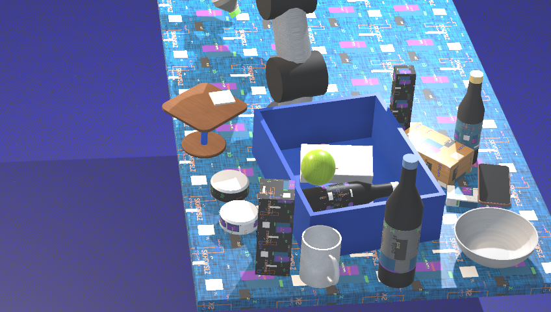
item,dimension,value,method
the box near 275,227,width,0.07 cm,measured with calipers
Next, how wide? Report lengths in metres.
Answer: I think there's been a mix-up: it looks like 0.07 metres, not 0.07 cm.
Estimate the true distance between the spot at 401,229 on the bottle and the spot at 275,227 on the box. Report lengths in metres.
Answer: 0.25 metres
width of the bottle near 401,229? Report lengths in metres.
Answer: 0.07 metres
